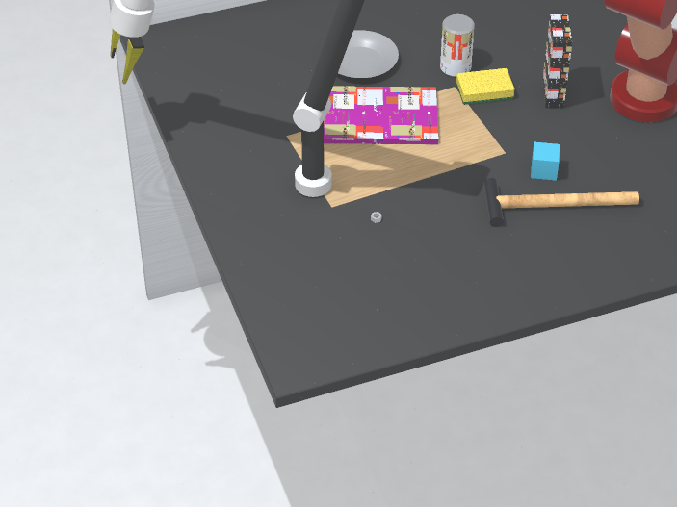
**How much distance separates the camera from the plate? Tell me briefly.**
The camera is 340 cm from the plate.

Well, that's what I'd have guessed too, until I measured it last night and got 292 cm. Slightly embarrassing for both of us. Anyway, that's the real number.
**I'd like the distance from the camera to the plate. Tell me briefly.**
292 cm.

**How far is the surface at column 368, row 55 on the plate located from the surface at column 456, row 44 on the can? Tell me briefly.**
18 cm

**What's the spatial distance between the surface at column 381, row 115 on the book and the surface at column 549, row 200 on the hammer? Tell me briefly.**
I get 35 cm.

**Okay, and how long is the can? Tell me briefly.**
It's 11 cm long.

